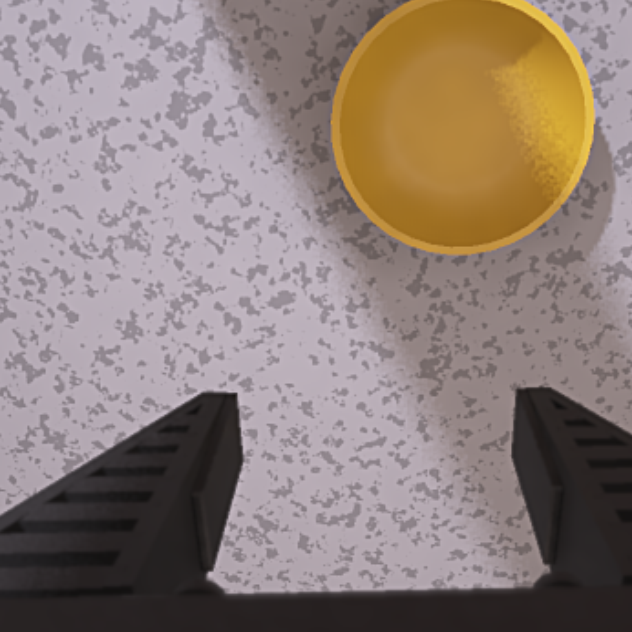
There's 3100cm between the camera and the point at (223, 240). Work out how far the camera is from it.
That 3100cm doesn't fit this picture. I'd estimate 29cm.
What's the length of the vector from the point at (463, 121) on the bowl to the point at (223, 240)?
About 11cm.
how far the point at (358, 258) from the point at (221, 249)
About 6cm.
